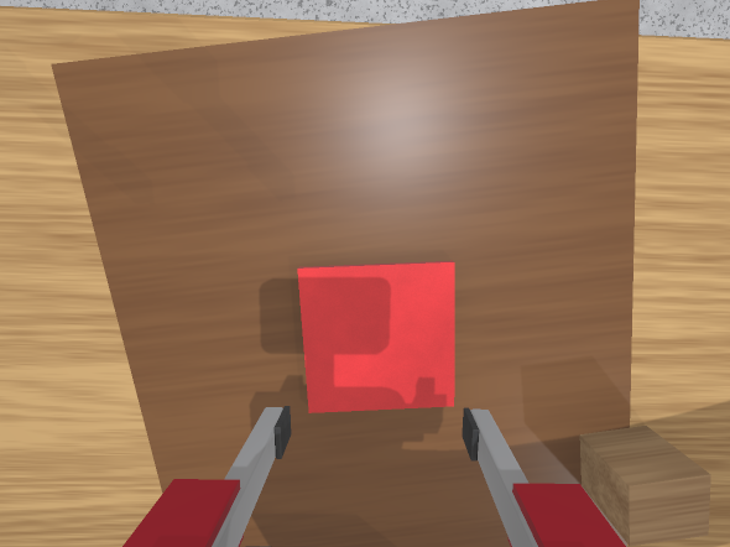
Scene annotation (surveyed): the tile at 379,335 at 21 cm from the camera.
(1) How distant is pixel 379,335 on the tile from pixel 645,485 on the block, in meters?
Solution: 0.154 m
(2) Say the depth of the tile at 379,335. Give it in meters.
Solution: 0.21 m
